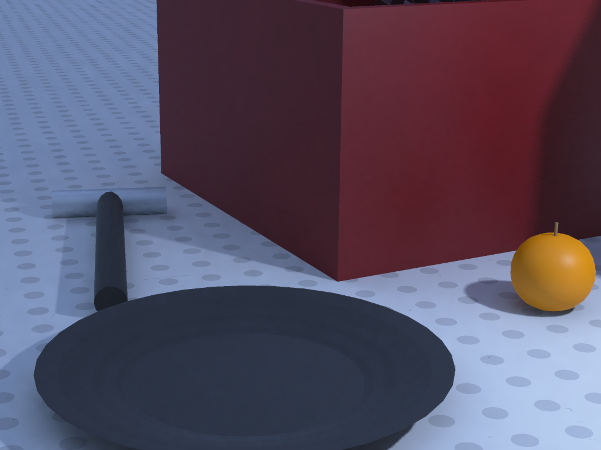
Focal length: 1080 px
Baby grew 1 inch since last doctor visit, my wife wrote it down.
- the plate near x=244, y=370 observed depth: 28 inches.
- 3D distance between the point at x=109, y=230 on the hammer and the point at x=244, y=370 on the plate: 11 inches.
